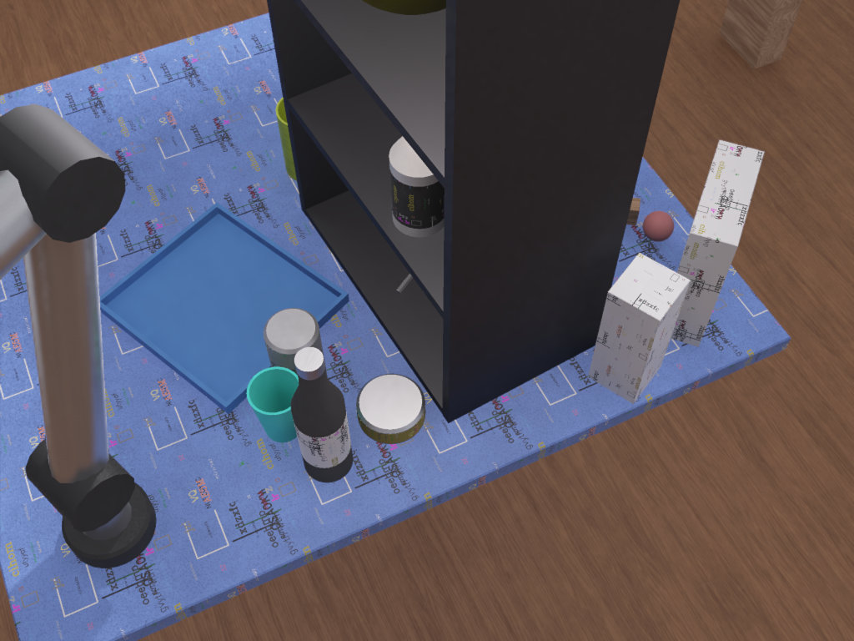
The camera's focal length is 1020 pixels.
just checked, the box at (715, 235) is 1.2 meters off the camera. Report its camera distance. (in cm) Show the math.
Depth ≈ 120.0 cm (as stated)
So the depth is 120.0 cm.
